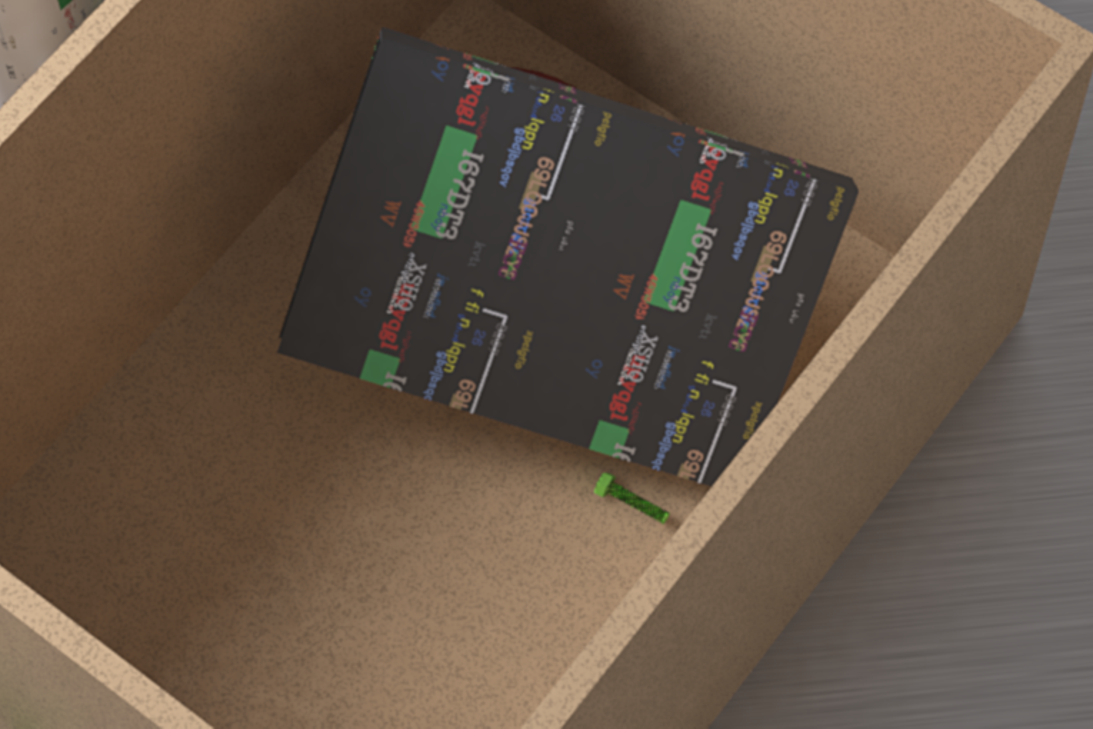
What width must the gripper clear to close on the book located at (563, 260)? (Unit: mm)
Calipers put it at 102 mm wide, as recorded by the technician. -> 102 millimeters
